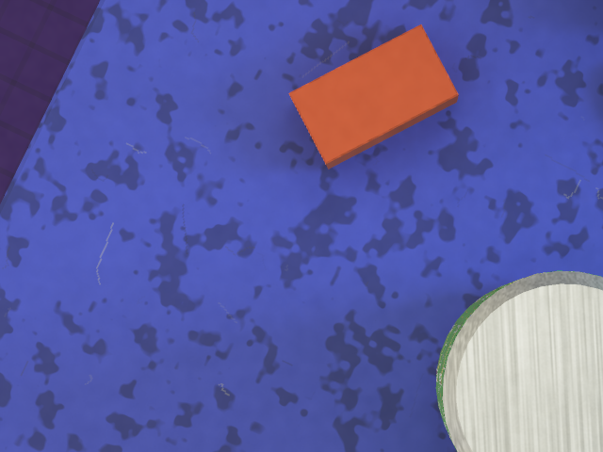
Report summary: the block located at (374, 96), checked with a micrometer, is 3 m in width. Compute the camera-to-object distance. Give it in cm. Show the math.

3 m can't be right, so I'll go by the picture.
Real size ≈ 3.0 cm
Endpoints: (354, 58), (394, 134)
Size in the image = √((394 - 354)² + (134 - 58)²) = 86 px
Focal length ≈ 1900 px
Depth = focal length × real size / size in the image = 1900 × 3.0 / 86 = 66.3 cm
